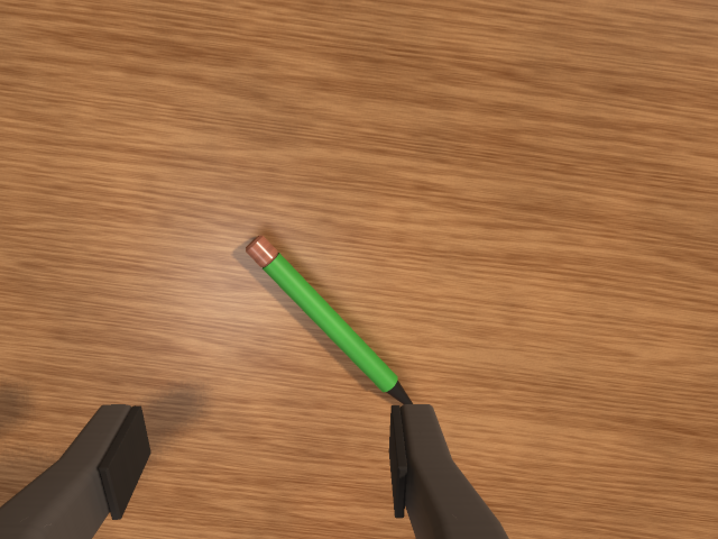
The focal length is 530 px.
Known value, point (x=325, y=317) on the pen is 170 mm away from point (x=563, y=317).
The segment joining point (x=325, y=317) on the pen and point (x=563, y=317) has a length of 170 mm.
